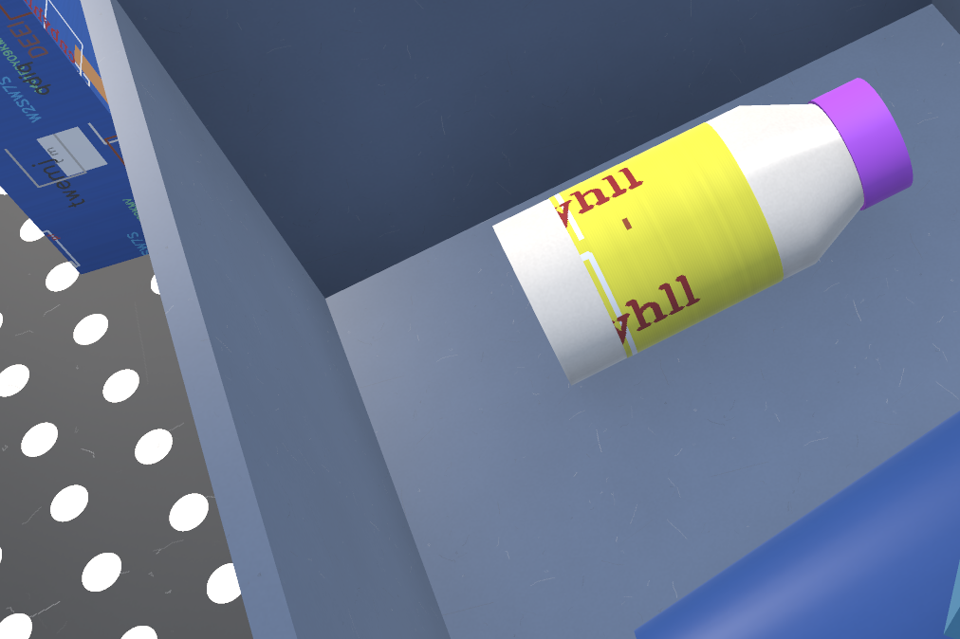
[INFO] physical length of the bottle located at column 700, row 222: 9.6 centimetres
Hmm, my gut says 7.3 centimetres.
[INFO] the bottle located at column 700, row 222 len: 9.6 centimetres
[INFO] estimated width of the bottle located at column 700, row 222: 4.2 centimetres
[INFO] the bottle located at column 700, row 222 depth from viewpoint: 33.6 centimetres
